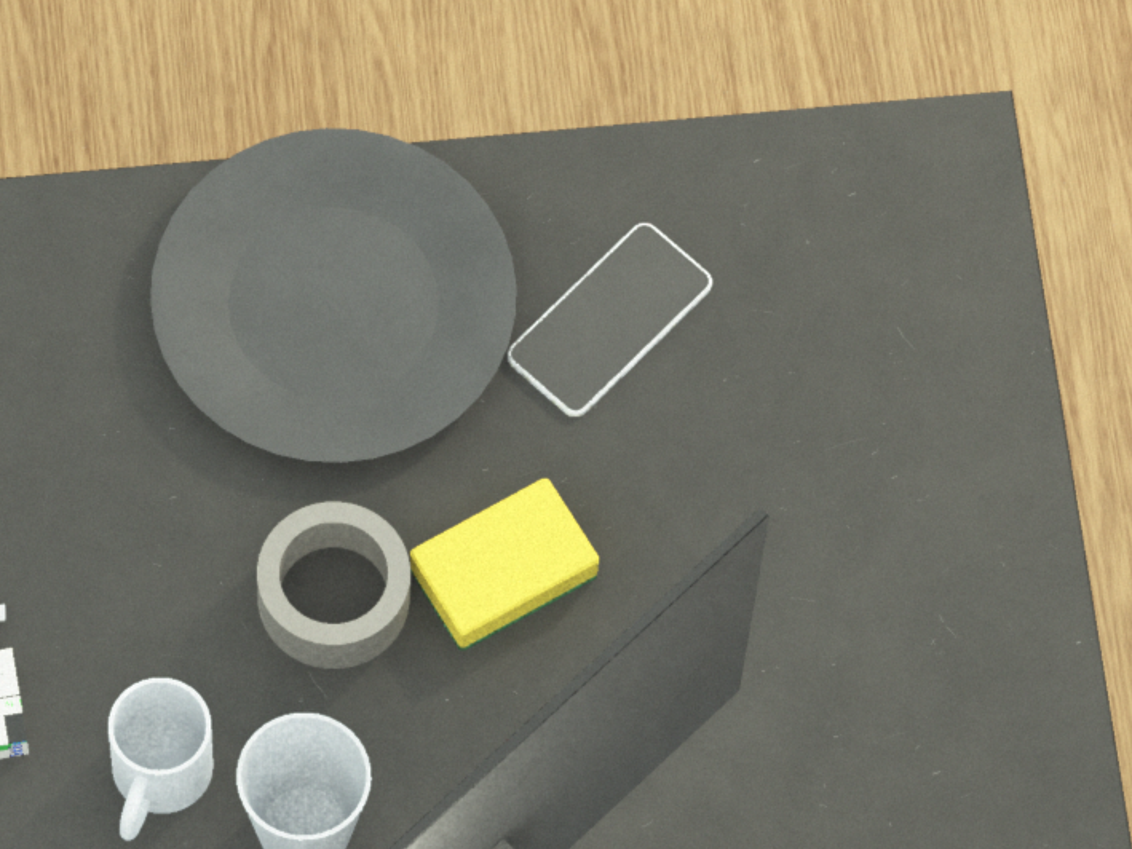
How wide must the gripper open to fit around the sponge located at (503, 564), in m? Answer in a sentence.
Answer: I'd estimate 0.08 m.
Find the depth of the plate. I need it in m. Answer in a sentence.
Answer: Its depth is about 4.38 m.
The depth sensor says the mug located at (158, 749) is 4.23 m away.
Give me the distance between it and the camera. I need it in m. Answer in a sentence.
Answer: The stated value is 4.23 m.
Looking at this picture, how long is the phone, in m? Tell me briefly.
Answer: 0.15 m end to end.
